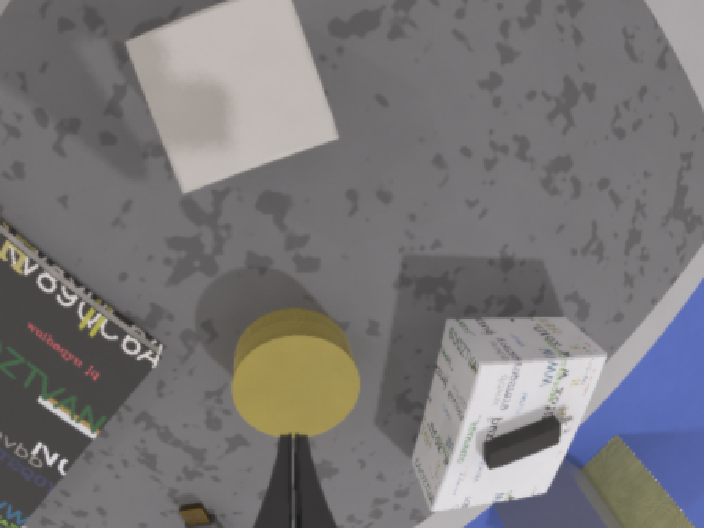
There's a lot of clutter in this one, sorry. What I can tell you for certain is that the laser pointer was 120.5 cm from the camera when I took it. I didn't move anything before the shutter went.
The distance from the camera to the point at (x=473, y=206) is 17 cm.
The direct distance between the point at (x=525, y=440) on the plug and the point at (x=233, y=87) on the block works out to 15.7 cm.
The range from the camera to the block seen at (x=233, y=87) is 10.2 cm.
